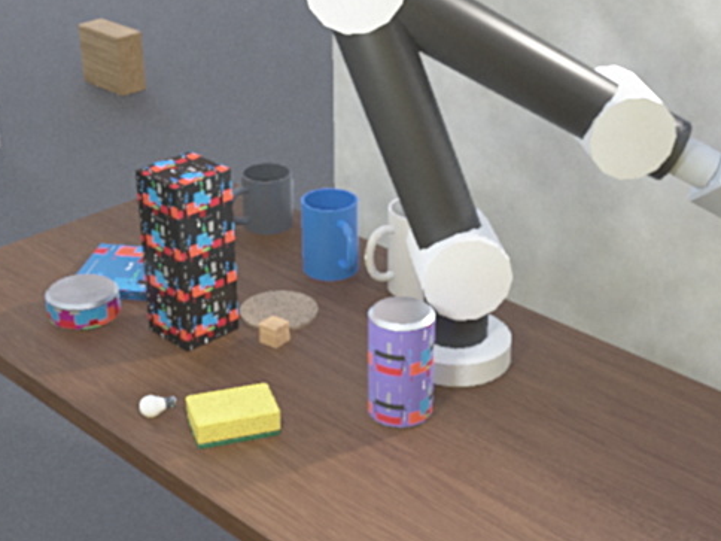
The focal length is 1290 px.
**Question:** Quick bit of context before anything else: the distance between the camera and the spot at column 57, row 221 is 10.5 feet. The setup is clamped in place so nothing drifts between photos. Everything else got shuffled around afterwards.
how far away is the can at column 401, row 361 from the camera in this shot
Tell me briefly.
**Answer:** Depth: 3.6 feet.

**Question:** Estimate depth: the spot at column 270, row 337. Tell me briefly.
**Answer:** 4.2 feet.

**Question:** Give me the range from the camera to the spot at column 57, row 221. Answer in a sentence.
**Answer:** It's 10.5 feet away.

